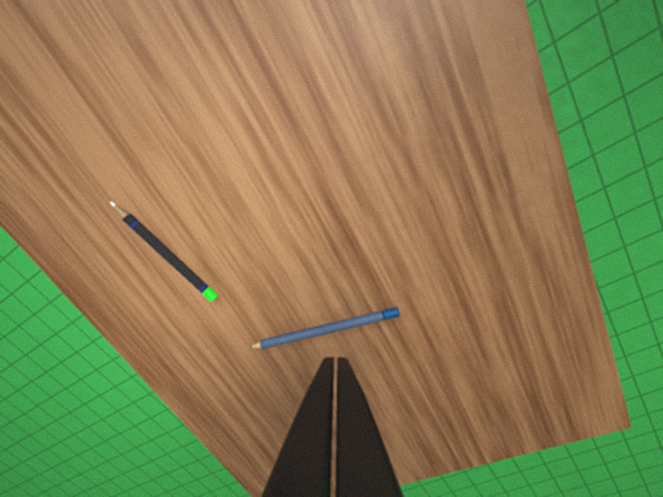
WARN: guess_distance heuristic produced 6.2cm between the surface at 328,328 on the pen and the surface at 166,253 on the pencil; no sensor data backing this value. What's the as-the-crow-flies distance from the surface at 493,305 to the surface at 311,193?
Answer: roughly 15.8cm
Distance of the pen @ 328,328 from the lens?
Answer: roughly 22.6cm
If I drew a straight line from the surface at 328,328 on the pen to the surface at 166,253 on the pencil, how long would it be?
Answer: roughly 13.3cm
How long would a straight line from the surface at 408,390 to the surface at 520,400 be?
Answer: roughly 9.5cm
